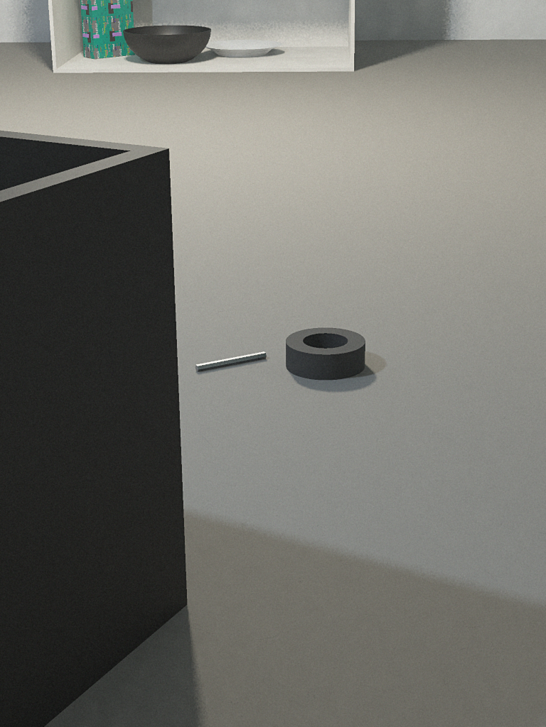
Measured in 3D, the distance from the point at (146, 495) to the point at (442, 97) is 1.551 m.
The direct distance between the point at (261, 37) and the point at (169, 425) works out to 2.118 m.
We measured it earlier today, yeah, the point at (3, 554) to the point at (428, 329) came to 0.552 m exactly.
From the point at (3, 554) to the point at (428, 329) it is 0.552 m.
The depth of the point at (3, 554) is 0.482 m.
